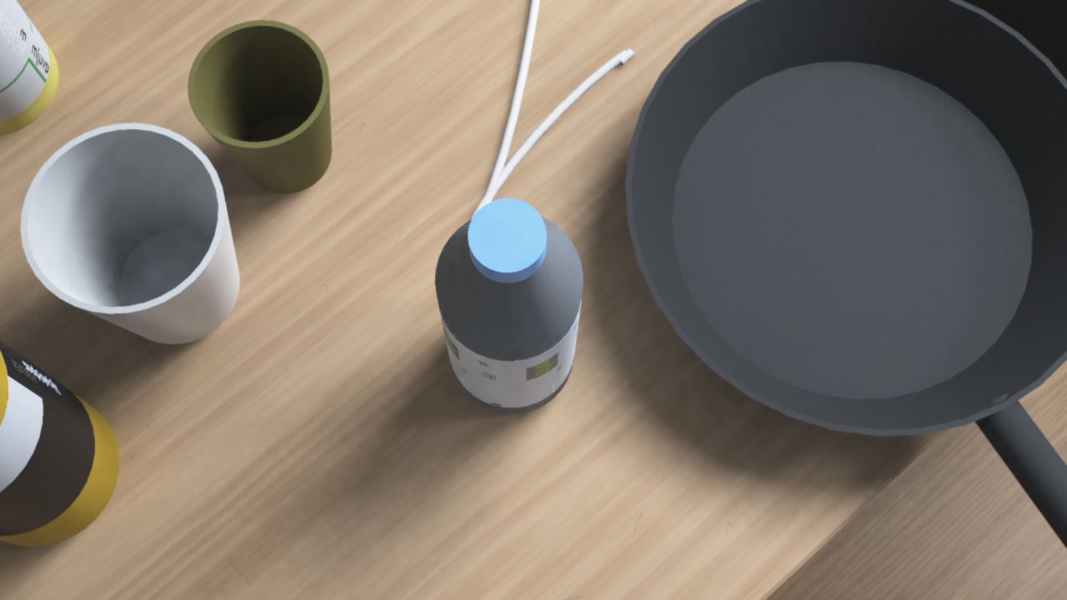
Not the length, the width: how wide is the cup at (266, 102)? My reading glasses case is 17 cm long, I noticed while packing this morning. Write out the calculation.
Depth ≈ 67.0 cm
Edges: (214, 37), (330, 160)
Span in pixels = √((330 − 214)² + (160 − 37)²) = 169 px
Focal length ≈ 1360 px
Real span = depth × span in pixels / focal length = 67.0 × 169 / 1360 = 8.3 cm
